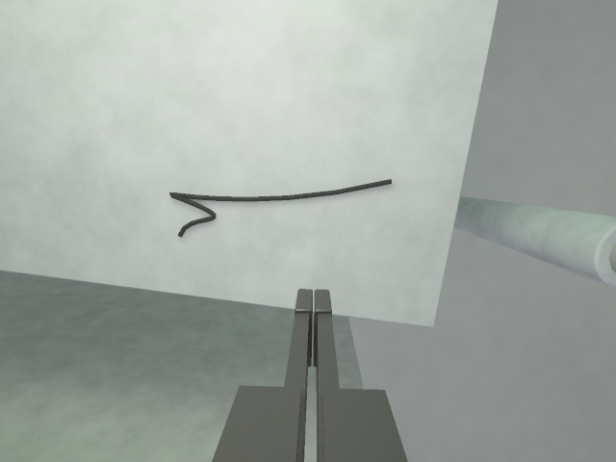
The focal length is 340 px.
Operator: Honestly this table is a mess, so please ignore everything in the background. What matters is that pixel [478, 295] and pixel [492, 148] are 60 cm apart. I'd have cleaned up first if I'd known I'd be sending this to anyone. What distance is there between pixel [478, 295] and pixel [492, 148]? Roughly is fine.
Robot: 60 cm
